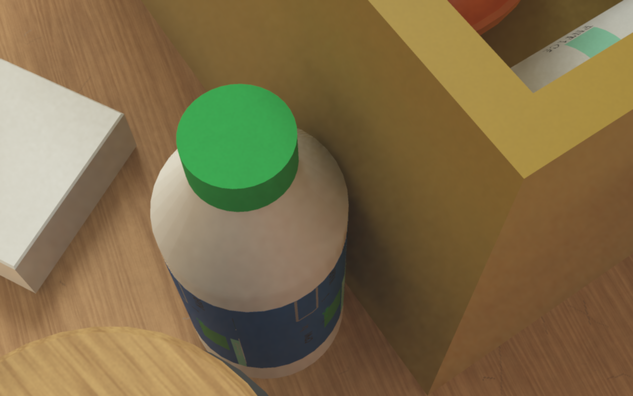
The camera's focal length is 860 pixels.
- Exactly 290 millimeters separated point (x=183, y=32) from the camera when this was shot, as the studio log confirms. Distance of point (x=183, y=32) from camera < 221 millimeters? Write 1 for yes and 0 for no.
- 0
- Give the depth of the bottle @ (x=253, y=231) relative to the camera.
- about 186 millimeters
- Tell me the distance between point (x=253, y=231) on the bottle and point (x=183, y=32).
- about 125 millimeters
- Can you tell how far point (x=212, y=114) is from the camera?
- about 179 millimeters
